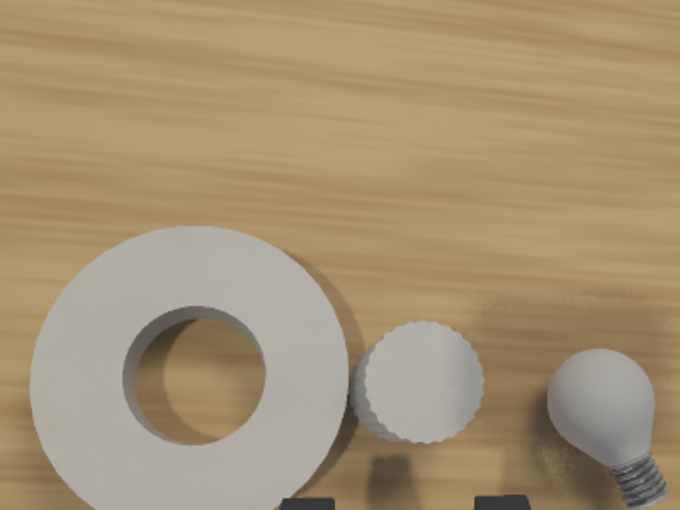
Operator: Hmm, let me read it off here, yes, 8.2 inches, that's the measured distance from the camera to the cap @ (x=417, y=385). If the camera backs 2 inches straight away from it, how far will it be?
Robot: 10.2 inches
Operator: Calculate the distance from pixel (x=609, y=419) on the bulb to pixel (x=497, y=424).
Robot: 1.6 inches
